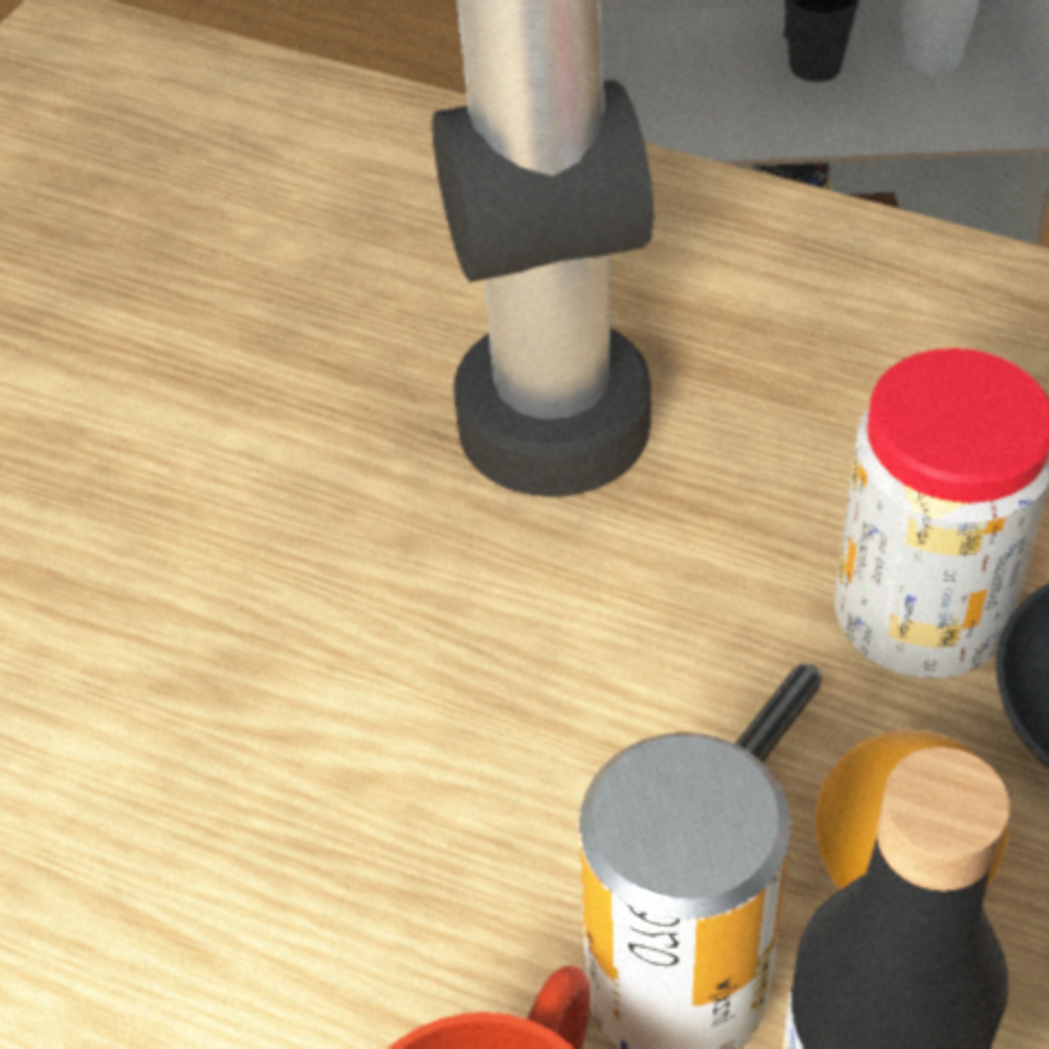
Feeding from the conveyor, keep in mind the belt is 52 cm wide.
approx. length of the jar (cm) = 13.5
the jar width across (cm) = 7.2
